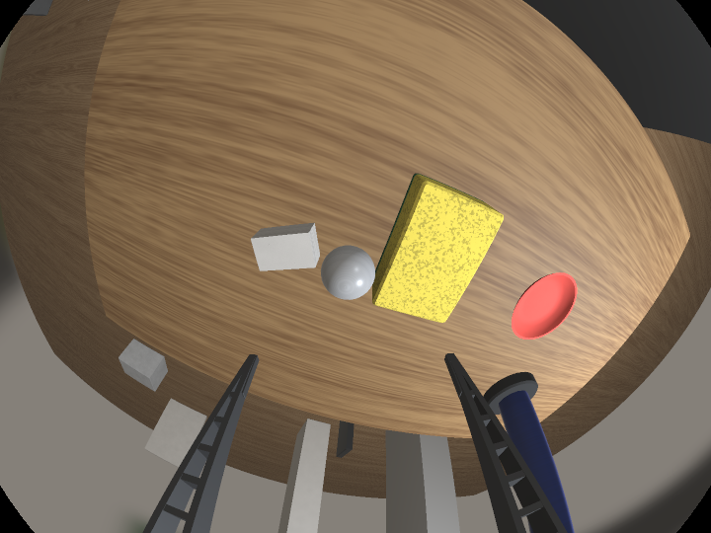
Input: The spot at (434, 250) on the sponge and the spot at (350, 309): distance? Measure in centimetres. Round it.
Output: From the spot at (434, 250) on the sponge to the spot at (350, 309) it is 11 cm.
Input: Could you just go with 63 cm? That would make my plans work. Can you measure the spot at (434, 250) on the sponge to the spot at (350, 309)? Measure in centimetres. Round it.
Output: Measured point to point, the spot at (434, 250) on the sponge and the spot at (350, 309) are 11 cm apart.
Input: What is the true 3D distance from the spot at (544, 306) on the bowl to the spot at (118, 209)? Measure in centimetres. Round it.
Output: A straight line from the spot at (544, 306) on the bowl to the spot at (118, 209) would be 51 cm long.
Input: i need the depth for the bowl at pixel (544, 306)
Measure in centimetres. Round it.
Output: In camera coordinates, the bowl at pixel (544, 306) has a depth of 24 cm.
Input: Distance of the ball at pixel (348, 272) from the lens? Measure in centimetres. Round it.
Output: Seen from the camera, the ball at pixel (348, 272) lies at a depth of 19 cm.
